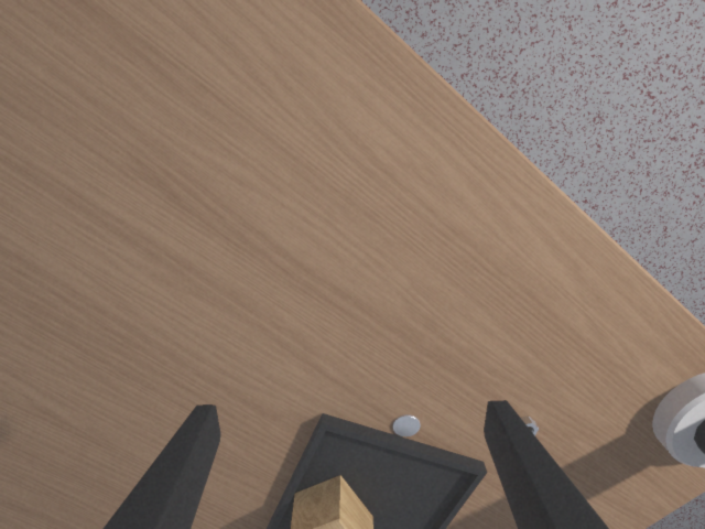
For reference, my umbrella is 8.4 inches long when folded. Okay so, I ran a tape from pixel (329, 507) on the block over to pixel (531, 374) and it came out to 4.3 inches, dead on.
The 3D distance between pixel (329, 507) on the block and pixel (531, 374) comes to 4.3 inches.
